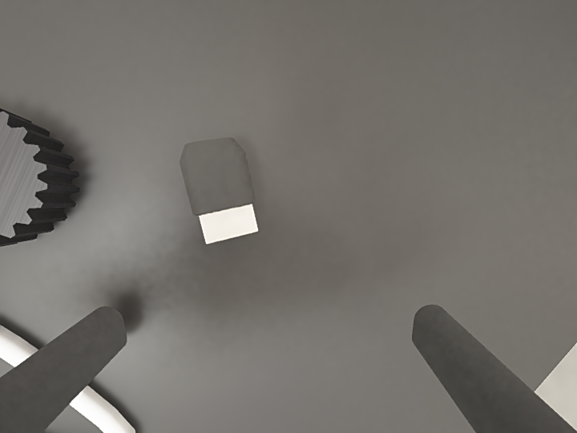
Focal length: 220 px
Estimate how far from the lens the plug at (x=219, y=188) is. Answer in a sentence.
It's roughly 81 mm from the lens.

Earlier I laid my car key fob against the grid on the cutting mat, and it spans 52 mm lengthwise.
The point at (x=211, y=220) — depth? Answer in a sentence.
It's 83 mm away.

